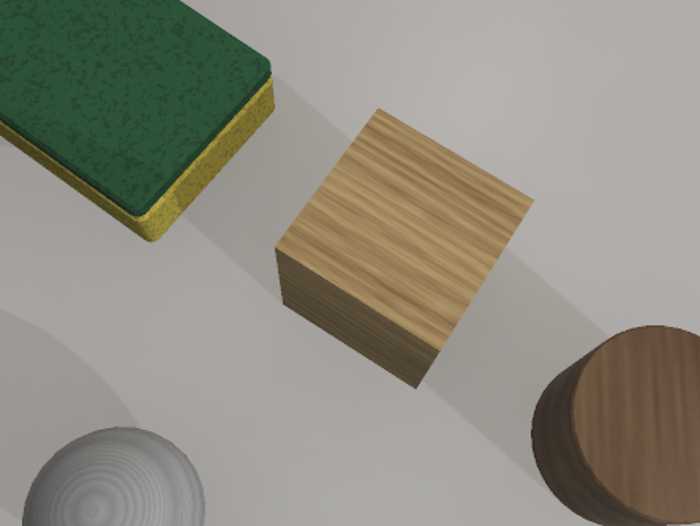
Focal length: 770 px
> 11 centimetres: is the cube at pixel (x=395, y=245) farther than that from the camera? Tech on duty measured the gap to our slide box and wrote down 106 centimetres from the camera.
yes
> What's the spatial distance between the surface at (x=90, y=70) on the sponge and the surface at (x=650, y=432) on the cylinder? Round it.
17 centimetres or so.
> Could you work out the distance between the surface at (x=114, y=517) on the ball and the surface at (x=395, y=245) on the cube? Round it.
Close to 8 centimetres.
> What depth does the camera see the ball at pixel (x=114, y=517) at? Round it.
The ball at pixel (x=114, y=517) sits about 16 centimetres away.
